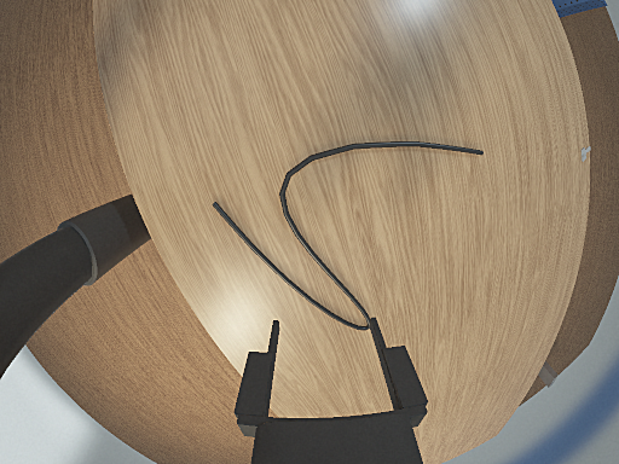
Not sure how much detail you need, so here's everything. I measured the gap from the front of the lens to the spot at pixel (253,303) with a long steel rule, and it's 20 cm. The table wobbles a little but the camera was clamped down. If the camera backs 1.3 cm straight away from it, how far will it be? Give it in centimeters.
21.3 cm

